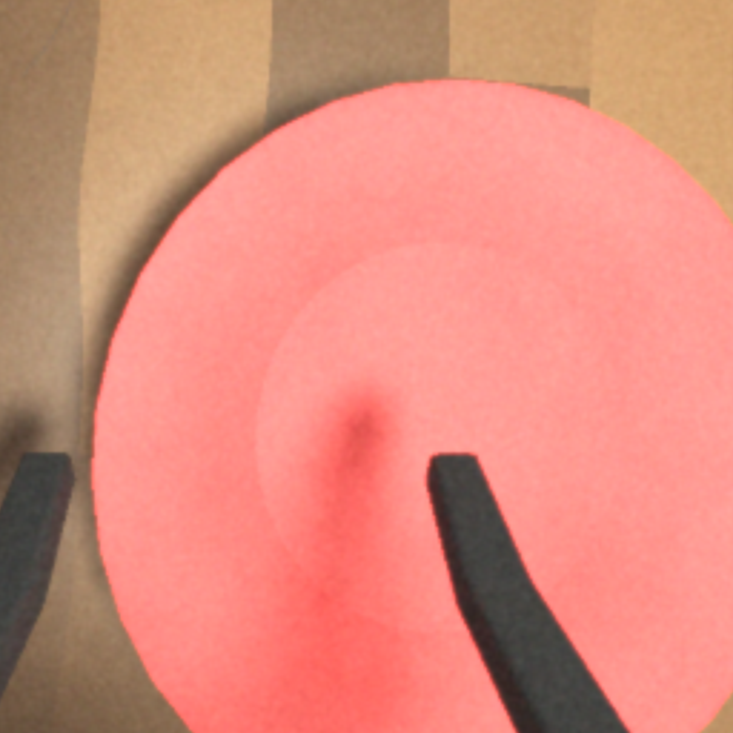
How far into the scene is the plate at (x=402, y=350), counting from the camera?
about 173 mm

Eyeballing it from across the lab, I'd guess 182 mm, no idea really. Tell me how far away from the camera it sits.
about 173 mm

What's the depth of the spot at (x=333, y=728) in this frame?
about 167 mm

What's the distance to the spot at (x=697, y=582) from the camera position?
about 192 mm

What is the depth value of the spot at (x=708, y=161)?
about 197 mm

